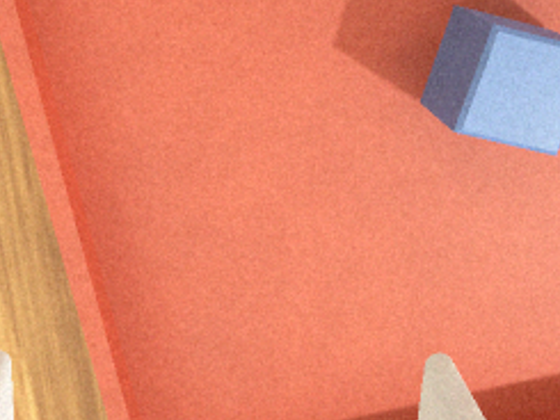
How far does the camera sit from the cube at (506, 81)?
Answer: It's about 21.8cm away.
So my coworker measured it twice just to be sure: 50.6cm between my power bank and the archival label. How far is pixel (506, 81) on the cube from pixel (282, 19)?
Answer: Roughly 5.8cm.
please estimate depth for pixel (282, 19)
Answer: 23.1cm or so.
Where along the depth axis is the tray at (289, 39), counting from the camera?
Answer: The depth is 23.3cm.
